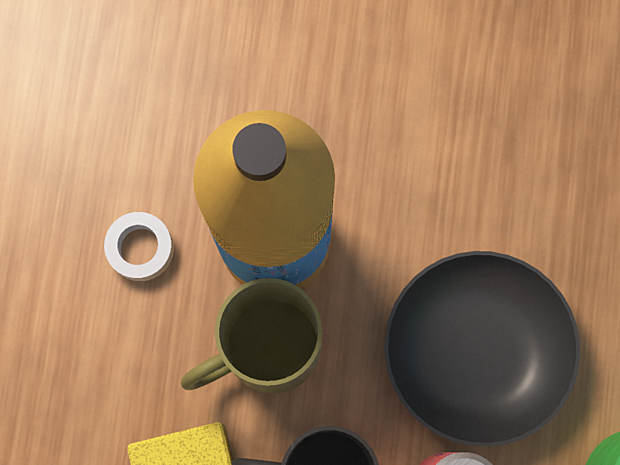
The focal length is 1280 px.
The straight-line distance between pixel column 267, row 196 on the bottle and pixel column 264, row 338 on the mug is 0.279 m.
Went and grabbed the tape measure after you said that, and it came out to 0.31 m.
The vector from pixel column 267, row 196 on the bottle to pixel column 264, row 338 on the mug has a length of 0.31 m.
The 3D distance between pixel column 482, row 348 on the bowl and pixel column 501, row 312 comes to 0.036 m.
